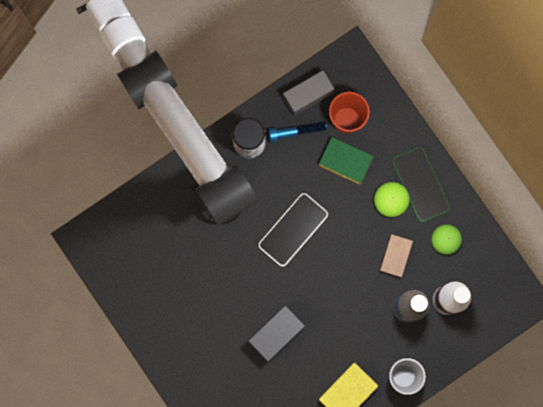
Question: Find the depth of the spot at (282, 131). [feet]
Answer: Approx. 10 feet

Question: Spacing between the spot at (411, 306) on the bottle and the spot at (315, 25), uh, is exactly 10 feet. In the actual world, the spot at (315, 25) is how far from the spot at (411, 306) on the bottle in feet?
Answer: 10 feet

